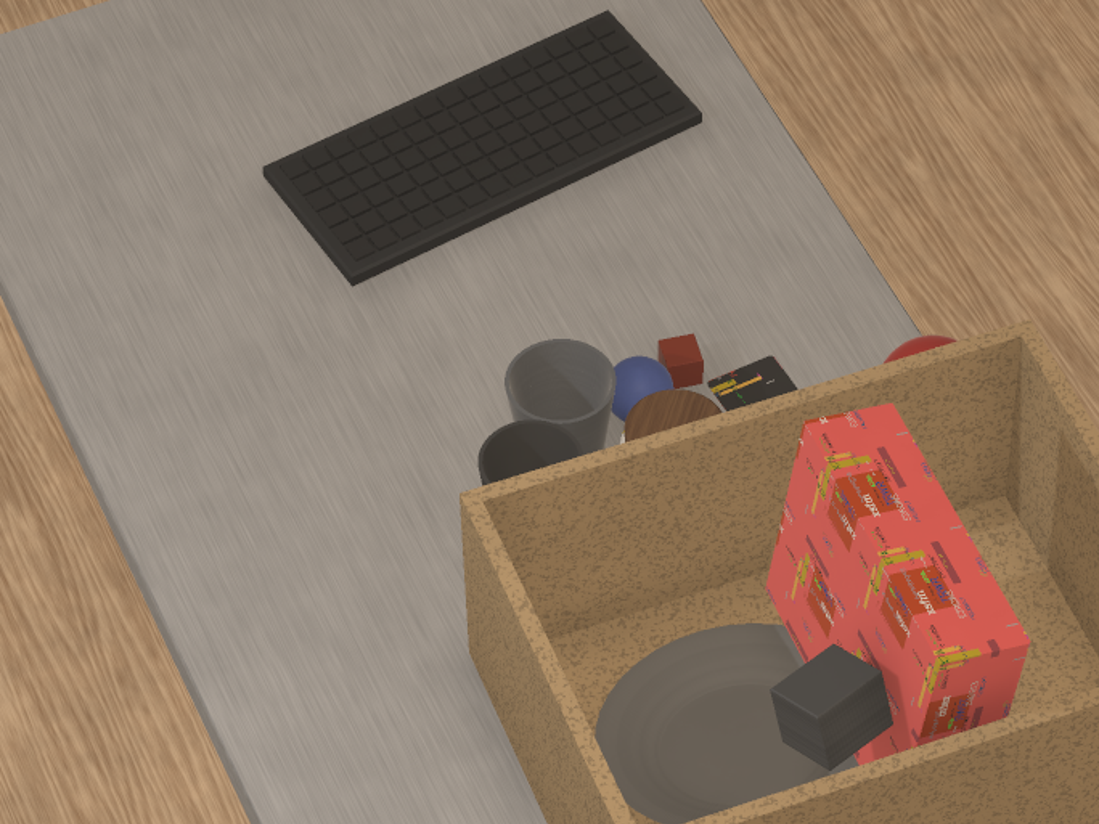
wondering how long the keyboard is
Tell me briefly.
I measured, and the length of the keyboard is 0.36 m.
0.36 m.
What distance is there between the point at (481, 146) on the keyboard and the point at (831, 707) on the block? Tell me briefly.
It comes to 0.82 m.
